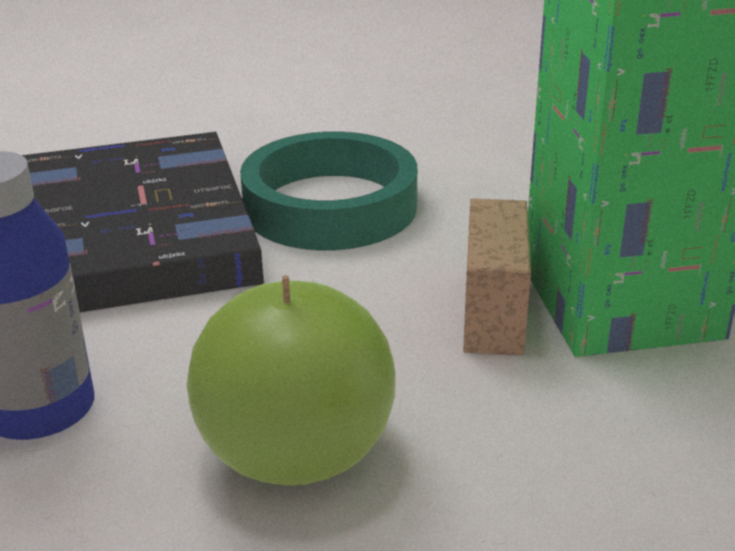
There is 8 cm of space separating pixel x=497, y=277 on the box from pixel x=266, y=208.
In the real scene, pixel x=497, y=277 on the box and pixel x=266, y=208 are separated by 8 cm, point to point.
